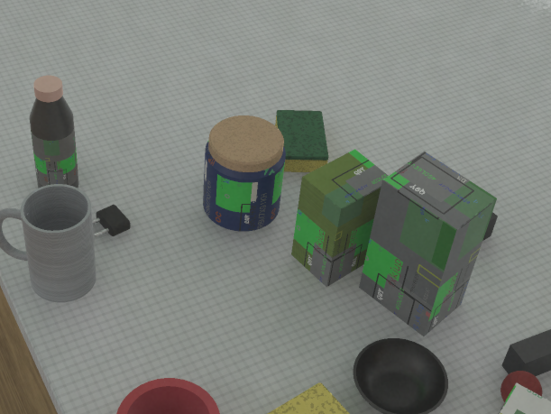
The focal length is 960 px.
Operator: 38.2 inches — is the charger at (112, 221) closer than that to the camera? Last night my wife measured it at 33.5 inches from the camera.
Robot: Yes.
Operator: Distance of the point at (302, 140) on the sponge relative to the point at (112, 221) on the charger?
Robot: Around 8.1 inches.
